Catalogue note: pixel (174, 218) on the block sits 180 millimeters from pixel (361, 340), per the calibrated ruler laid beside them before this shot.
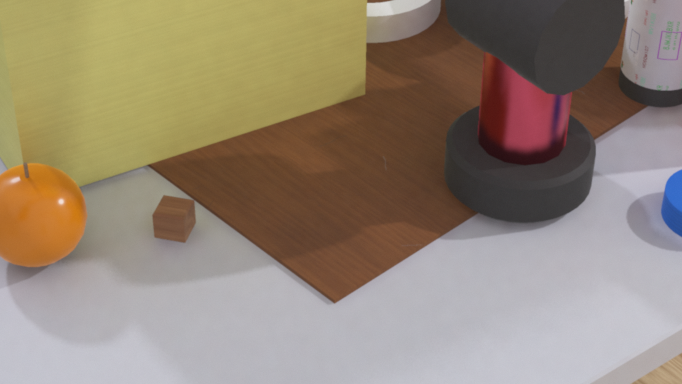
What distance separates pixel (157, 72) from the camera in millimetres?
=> 1144 millimetres.
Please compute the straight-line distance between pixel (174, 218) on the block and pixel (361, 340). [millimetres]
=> 180 millimetres.
